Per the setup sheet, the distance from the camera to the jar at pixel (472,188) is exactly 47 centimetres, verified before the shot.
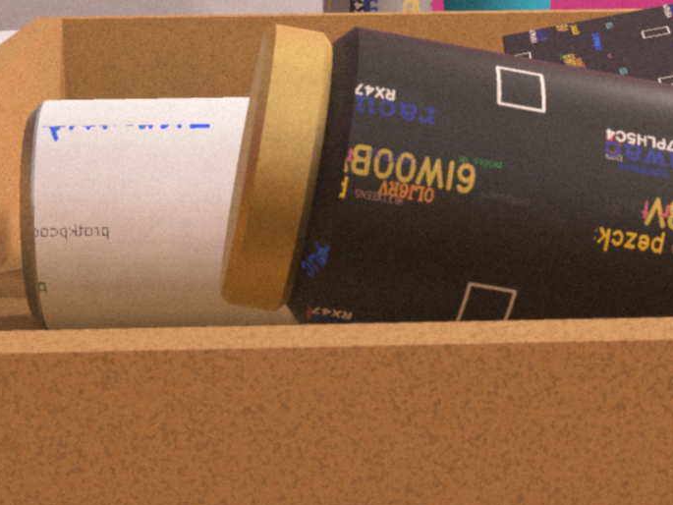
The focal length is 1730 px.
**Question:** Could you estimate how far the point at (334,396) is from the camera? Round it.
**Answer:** roughly 37 centimetres

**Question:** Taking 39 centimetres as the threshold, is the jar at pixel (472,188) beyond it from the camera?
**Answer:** yes

